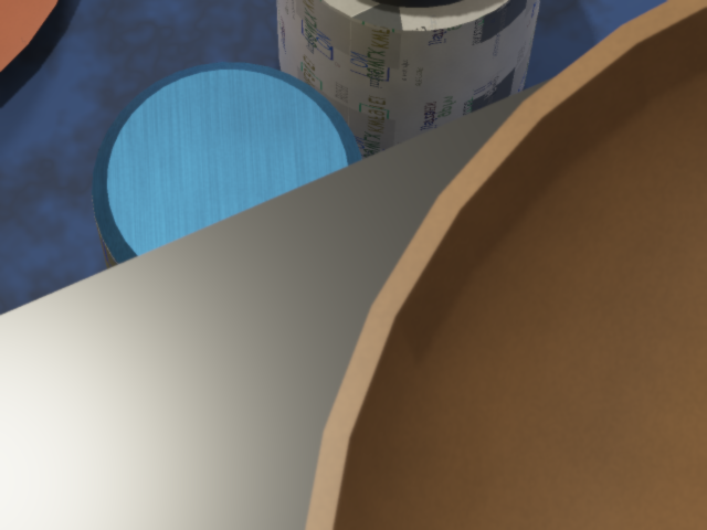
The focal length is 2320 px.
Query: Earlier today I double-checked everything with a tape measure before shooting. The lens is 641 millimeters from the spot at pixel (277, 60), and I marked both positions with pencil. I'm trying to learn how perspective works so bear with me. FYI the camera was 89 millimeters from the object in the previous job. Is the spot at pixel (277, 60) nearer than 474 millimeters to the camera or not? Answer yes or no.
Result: no
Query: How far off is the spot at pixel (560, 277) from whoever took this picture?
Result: ~268 millimeters
